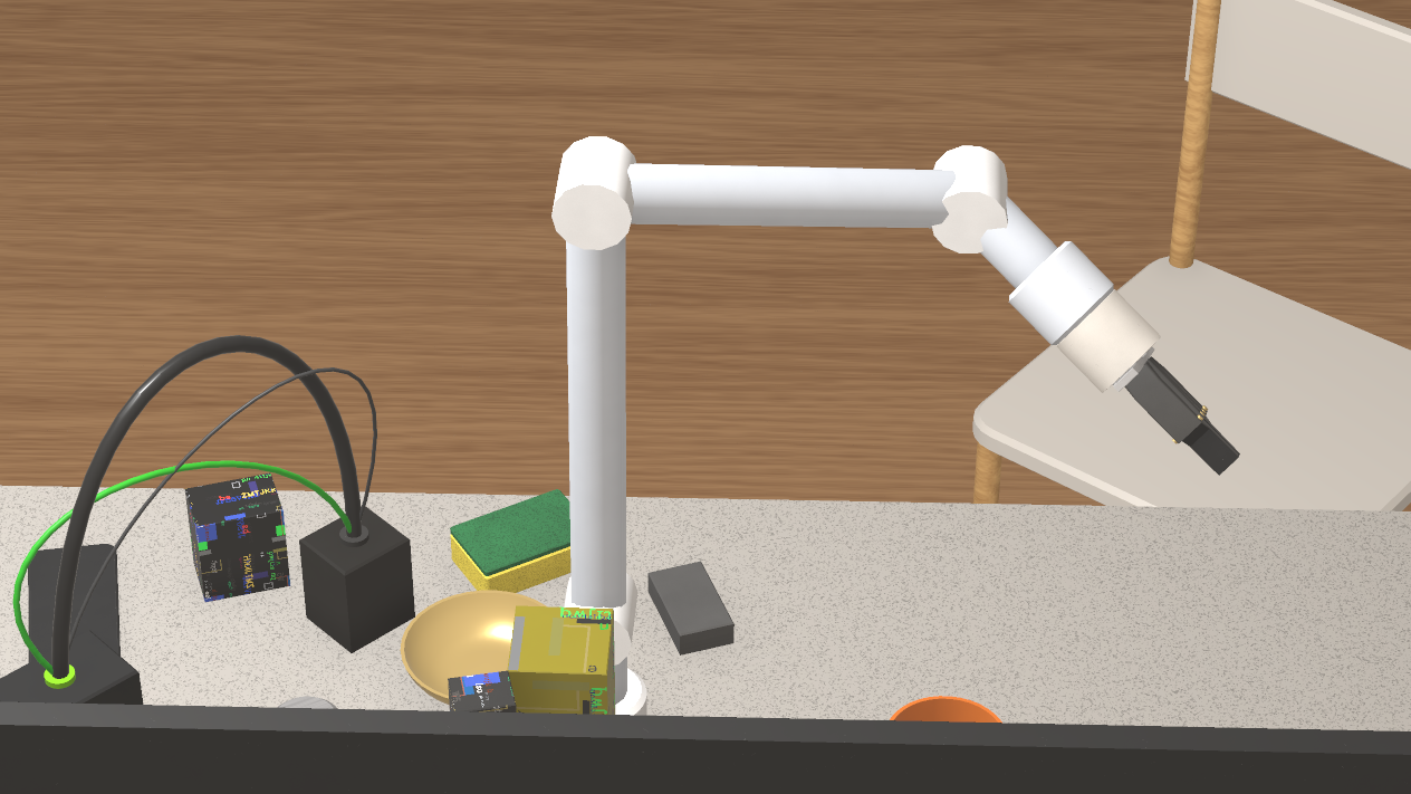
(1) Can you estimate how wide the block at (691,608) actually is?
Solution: Width-wise, the block at (691,608) comes in at 0.05 m.
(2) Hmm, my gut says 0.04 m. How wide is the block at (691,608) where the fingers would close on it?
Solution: The block at (691,608) measures 0.05 m across.
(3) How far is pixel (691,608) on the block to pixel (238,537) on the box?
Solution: In the real scene, pixel (691,608) on the block and pixel (238,537) on the box are separated by 0.37 m, point to point.
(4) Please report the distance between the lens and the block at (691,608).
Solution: The depth of the block at (691,608) is 2.68 m.
